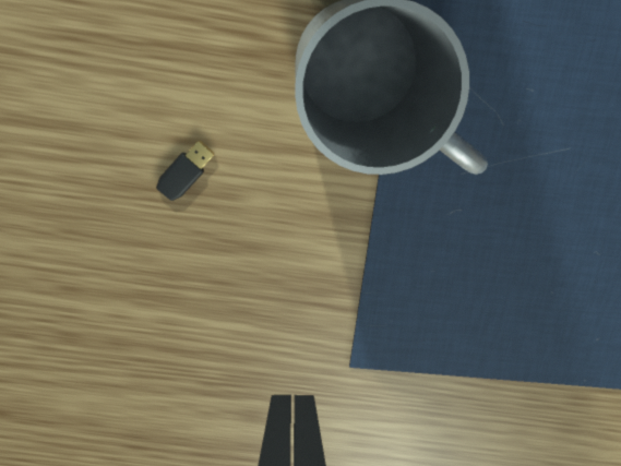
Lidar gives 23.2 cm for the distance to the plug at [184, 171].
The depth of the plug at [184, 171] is 23.2 cm.
